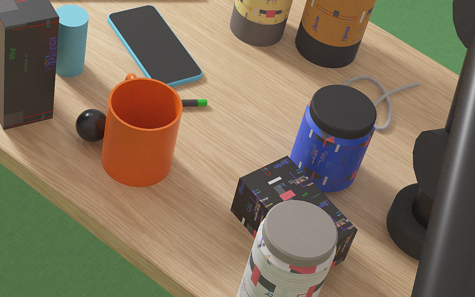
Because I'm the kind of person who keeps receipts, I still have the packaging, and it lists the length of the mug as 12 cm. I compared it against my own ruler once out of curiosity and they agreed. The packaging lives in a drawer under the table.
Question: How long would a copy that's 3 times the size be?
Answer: It works out to 36 cm.

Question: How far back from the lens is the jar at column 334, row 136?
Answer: The camera is 106.9 cm from the jar at column 334, row 136.

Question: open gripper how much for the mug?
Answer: 7.7 cm wide.

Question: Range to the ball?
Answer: 109.3 cm from the camera.

